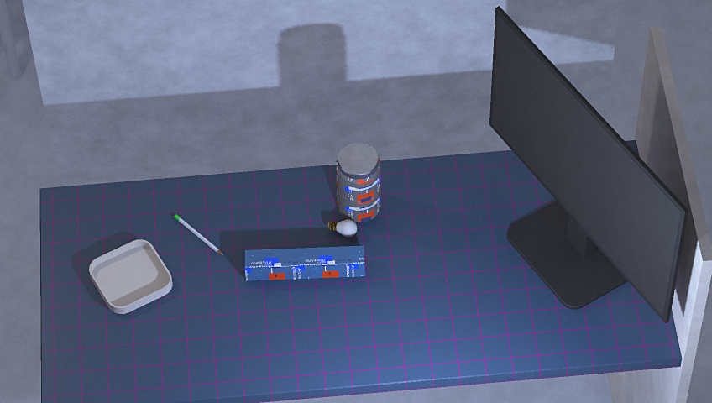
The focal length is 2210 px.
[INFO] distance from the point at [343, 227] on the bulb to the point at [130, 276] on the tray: 41 cm.
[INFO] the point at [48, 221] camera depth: 418 cm.
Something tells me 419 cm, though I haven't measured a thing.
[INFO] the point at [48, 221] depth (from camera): 418 cm.
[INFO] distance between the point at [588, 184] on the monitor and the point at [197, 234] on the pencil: 75 cm.
